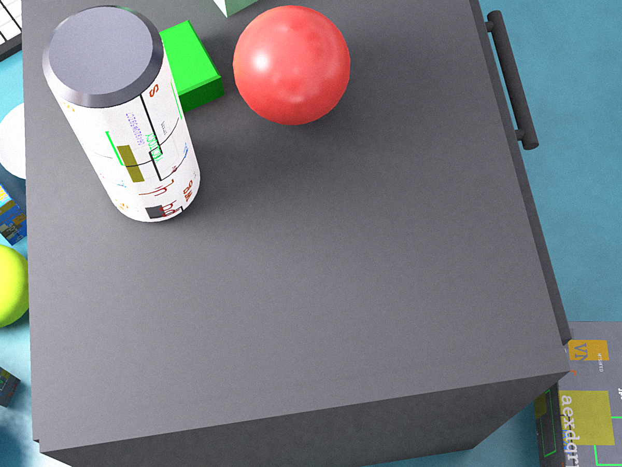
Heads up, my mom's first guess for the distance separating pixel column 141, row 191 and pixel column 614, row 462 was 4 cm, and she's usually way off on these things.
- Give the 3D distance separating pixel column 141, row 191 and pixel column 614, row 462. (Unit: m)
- 0.429 m
